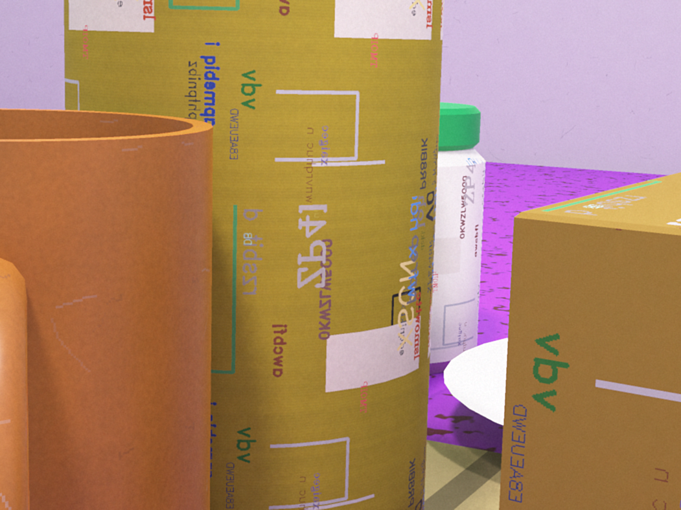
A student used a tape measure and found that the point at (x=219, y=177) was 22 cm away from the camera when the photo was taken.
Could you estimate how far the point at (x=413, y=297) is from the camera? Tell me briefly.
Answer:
Seen from the camera, the point at (x=413, y=297) lies at a depth of 24.3 cm.
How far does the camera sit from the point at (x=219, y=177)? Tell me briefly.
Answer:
The depth of the point at (x=219, y=177) is 22 cm.
